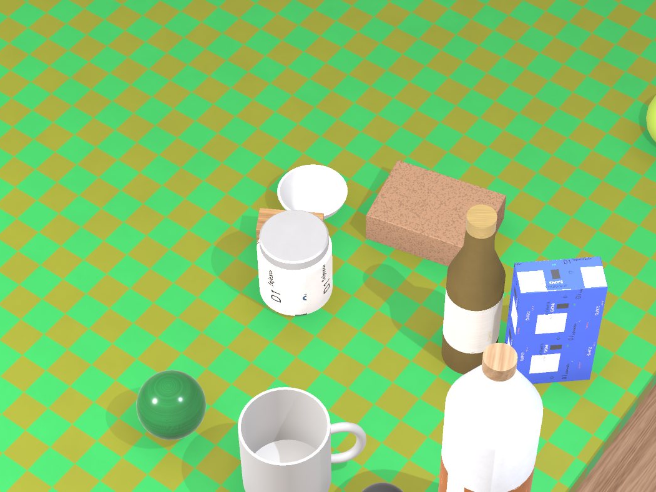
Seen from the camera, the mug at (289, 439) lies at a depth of 1.8m.
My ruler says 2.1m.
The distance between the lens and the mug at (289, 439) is 2.1m.
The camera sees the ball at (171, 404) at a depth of 2m.
